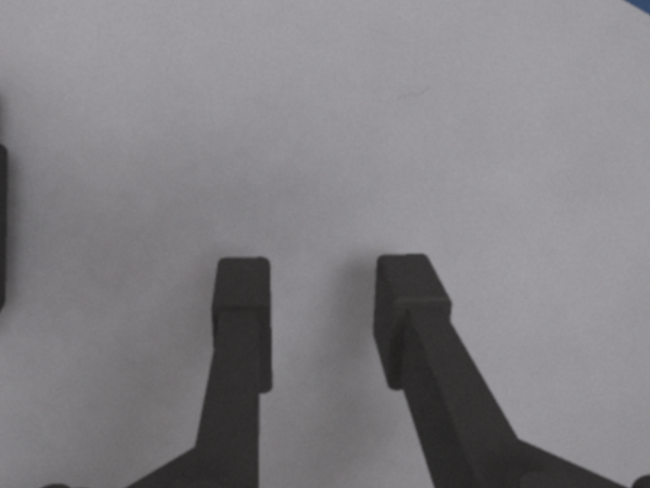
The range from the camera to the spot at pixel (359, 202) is 13.1 cm.
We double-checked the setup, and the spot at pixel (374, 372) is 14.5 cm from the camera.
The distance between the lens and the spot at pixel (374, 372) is 14.5 cm.
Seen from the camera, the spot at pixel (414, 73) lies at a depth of 11.8 cm.
